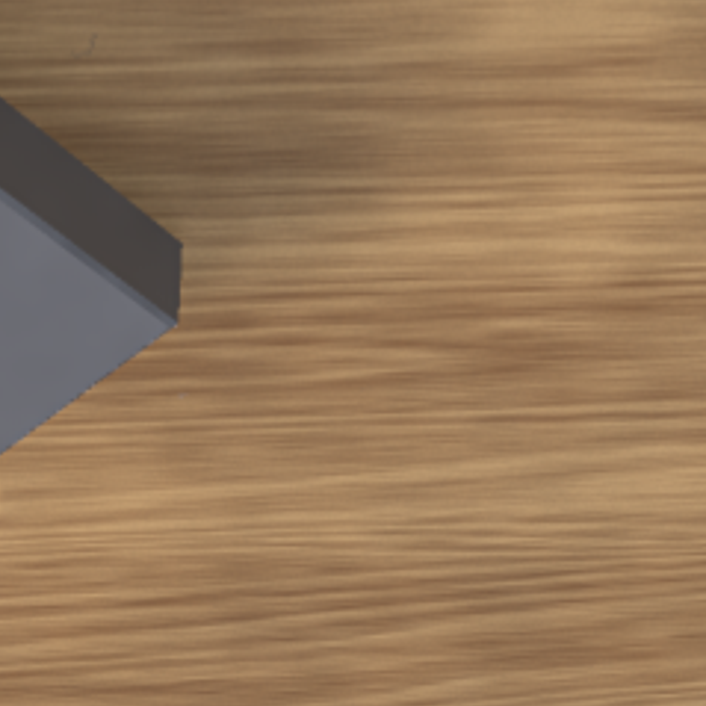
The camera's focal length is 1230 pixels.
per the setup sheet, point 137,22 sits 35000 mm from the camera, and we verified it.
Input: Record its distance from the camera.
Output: I think there's been a mix-up: it looks like 176 mm, not 35000 mm.
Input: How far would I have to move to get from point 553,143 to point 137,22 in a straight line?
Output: Roughly 69 mm
